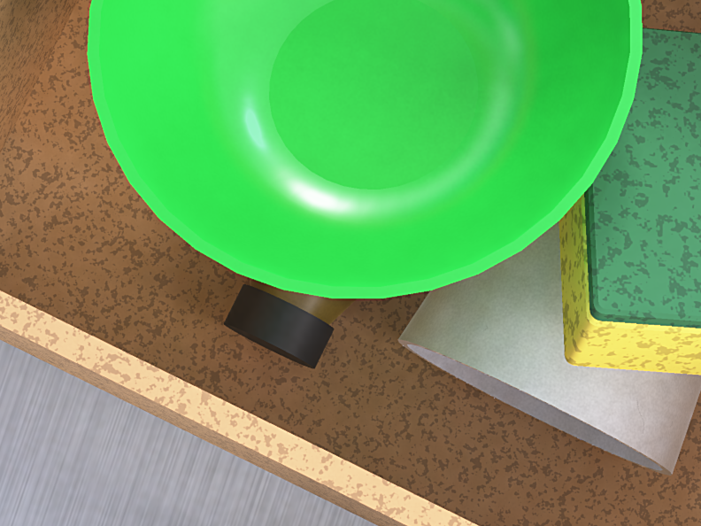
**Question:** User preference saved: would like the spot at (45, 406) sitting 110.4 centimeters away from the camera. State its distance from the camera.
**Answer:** 82.7 centimeters.

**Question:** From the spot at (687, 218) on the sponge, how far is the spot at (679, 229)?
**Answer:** 0.4 centimeters.

